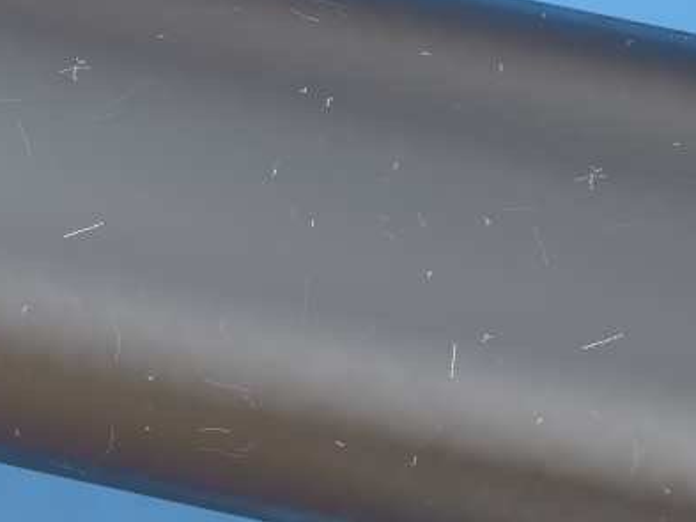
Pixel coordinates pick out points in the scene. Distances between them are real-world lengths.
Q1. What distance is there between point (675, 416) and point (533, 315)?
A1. 0.019 m

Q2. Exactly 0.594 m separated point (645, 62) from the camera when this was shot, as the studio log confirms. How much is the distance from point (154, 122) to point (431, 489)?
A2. 0.053 m

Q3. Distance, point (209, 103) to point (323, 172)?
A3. 0.016 m

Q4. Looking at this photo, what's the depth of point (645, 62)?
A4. 0.594 m

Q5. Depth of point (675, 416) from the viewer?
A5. 0.579 m

